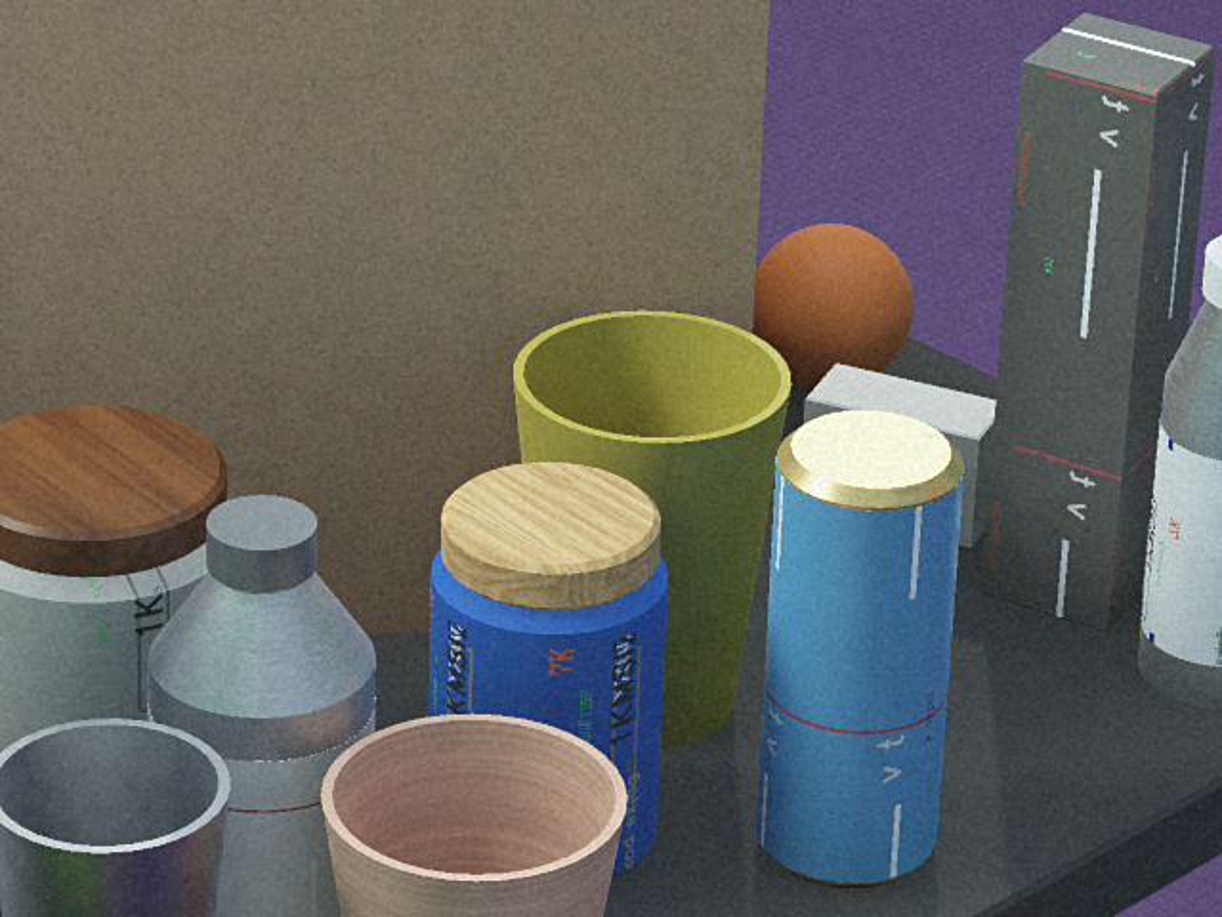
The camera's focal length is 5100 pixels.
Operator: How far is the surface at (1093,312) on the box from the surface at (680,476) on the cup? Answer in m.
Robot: 0.16
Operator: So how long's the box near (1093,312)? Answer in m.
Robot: 0.19
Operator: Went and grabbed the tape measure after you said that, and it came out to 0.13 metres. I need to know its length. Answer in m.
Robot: 0.13
